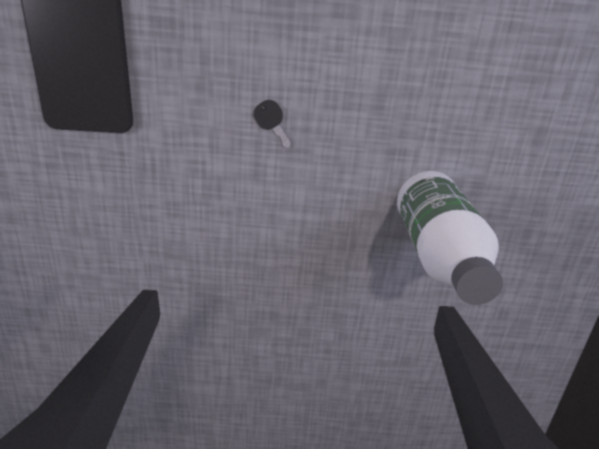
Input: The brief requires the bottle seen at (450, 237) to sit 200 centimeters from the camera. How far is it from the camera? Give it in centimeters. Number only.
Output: 32.4
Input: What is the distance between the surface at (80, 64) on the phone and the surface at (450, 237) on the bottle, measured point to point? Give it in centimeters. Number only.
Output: 32
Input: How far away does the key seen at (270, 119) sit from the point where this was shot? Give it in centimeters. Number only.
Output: 39.7
